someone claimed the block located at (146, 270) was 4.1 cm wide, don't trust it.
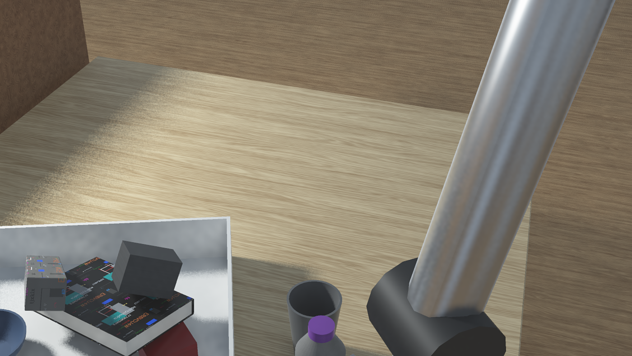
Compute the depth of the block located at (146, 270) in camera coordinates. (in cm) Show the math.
Actual size ≈ 8.2 cm
Edge pixels: (114, 265), (178, 276)
Apparent size = sqrt((178 - 114)^2 + (276 - 265)^2) = 65 px
Focal length ≈ 750 px
Distance = focal length * actual size / apparent size = 750 * 8.2 / 65 = 94.6 cm
